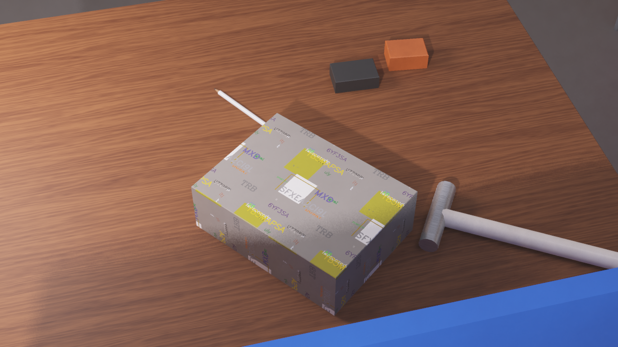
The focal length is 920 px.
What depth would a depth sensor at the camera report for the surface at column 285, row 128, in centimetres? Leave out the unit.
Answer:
128.8
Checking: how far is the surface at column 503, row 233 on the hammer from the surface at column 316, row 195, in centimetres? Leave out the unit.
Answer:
26.1
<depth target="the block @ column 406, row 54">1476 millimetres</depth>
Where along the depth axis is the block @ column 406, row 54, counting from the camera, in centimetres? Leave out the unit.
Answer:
147.6
